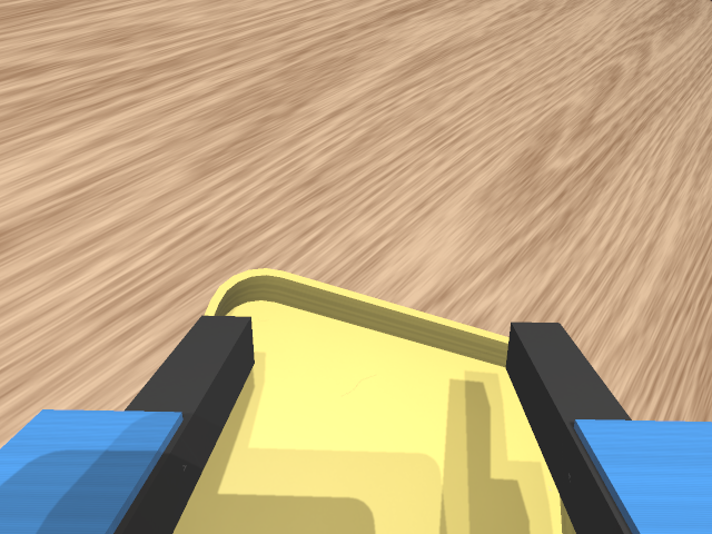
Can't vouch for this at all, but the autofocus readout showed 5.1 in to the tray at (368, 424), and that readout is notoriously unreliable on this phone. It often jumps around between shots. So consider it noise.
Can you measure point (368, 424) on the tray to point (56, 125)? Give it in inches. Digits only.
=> 5.5
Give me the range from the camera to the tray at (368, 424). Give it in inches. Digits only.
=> 5.4
